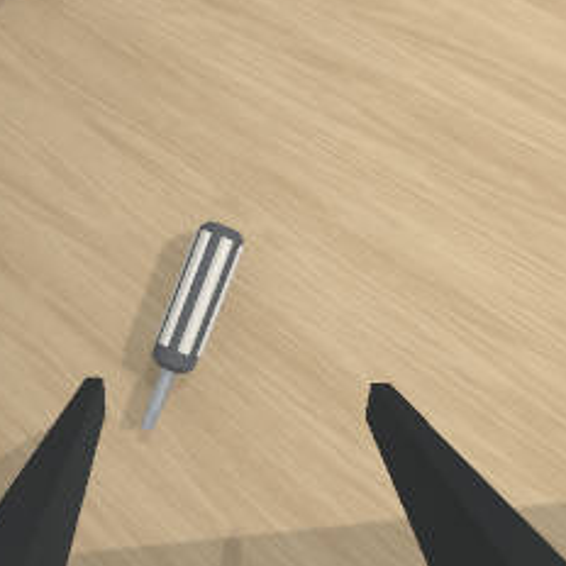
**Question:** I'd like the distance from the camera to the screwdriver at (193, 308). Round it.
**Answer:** 22cm

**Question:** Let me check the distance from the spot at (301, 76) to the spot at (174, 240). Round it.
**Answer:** 9cm

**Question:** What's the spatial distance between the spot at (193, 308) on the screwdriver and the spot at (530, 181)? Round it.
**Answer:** 14cm

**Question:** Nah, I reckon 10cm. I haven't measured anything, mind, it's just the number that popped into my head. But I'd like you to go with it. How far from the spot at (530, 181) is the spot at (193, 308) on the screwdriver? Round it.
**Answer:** 14cm

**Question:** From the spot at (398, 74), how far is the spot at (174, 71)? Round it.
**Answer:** 10cm

